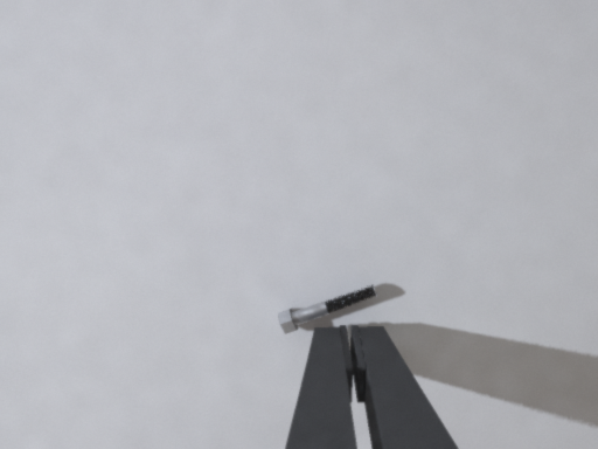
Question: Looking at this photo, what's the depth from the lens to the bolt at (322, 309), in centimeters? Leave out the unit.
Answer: 10.7

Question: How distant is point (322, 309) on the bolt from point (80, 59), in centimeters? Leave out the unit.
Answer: 6.6

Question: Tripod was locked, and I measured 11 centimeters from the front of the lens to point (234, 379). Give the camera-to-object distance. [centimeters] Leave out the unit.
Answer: 11

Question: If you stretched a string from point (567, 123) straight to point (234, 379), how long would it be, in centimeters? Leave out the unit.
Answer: 8.3

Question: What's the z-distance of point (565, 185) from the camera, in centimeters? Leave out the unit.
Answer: 9.5

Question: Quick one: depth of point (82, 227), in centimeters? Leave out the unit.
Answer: 9.6

